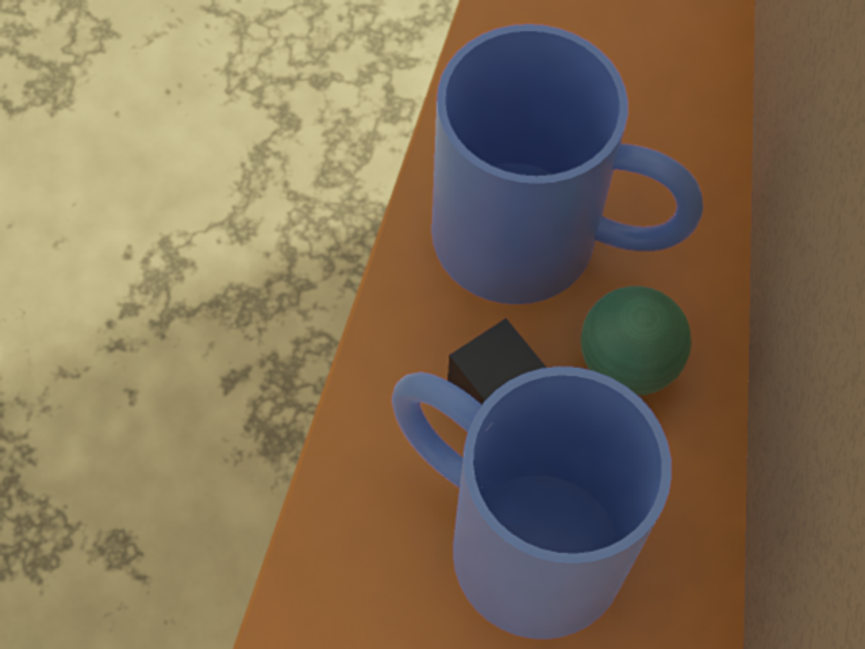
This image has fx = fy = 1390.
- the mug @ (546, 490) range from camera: 53 centimetres
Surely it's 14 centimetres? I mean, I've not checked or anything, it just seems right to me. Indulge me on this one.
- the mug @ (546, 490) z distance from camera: 53 centimetres
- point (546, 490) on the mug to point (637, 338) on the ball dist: 7 centimetres
